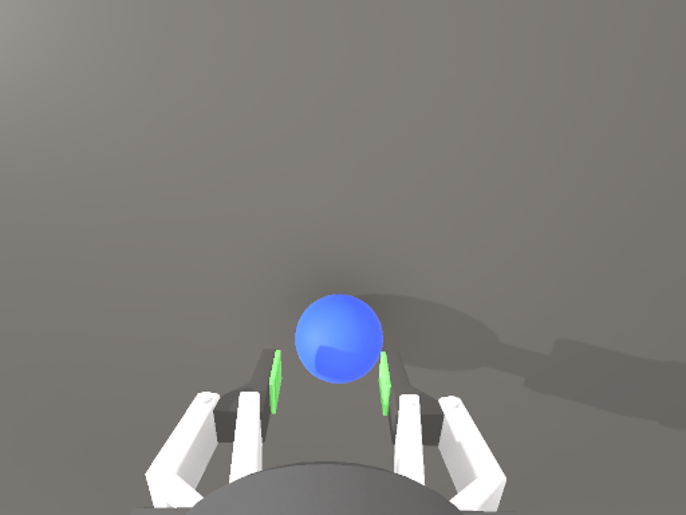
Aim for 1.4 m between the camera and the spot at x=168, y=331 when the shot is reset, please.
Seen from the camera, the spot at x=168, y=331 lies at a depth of 0.23 m.
